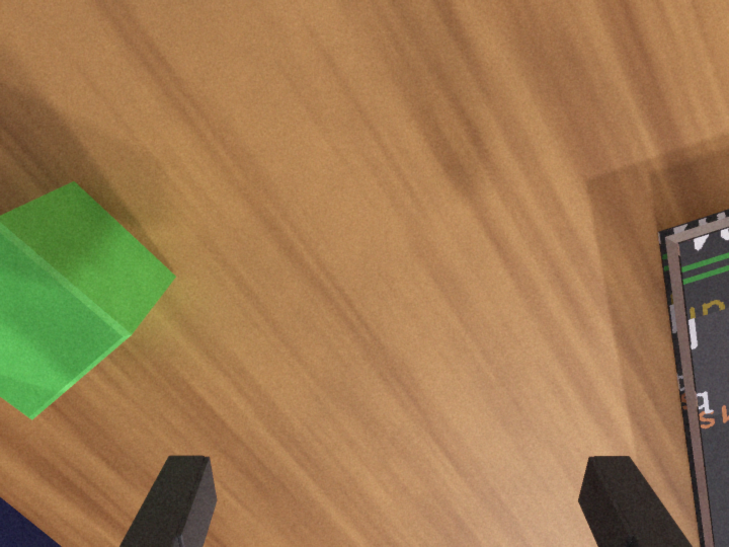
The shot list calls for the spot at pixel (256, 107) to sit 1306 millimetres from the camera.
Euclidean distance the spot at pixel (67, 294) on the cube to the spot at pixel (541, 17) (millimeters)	137
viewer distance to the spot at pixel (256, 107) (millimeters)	144
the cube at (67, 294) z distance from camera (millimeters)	122
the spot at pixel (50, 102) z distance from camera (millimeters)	142
